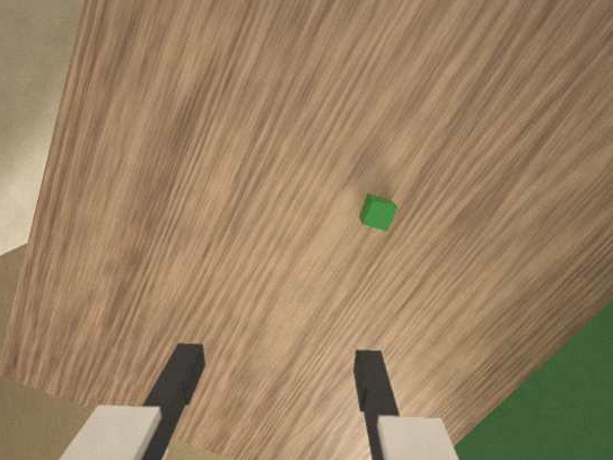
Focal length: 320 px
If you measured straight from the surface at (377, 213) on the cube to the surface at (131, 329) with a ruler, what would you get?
Somewhere around 340 millimeters.
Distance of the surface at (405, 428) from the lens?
I'd say 91 millimeters.
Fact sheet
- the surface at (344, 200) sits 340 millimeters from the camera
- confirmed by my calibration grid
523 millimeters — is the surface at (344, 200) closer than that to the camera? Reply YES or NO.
YES
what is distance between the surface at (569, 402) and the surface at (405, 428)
Straight line: 653 millimeters.
